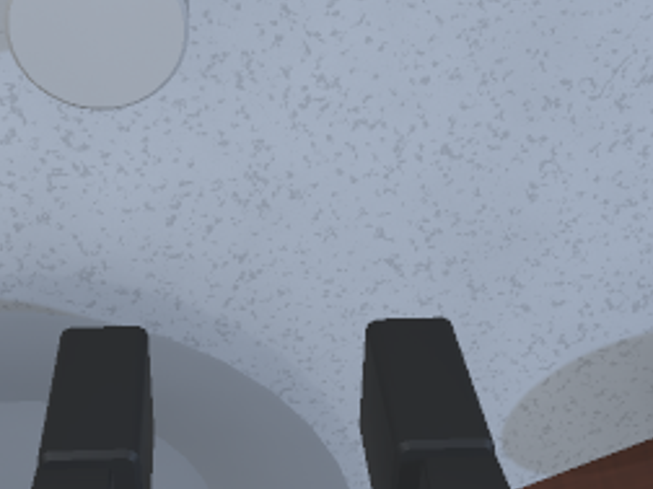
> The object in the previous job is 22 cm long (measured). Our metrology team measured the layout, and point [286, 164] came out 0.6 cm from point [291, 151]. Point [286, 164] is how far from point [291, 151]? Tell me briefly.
From what you told me, 0.6 cm.
